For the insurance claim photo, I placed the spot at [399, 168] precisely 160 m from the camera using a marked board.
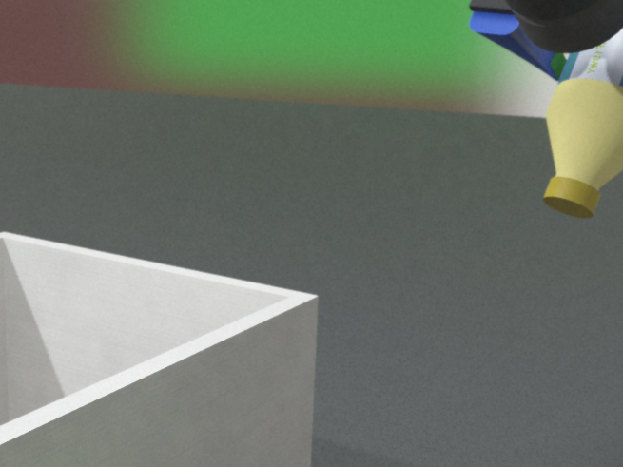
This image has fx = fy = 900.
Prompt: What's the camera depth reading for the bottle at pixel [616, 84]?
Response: 0.519 m

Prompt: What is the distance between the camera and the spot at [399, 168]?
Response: That 160 m doesn't fit this picture. I'd estimate 2.564 m.

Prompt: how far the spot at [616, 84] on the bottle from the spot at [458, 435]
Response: 0.441 m

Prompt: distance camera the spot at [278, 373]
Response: 0.493 m

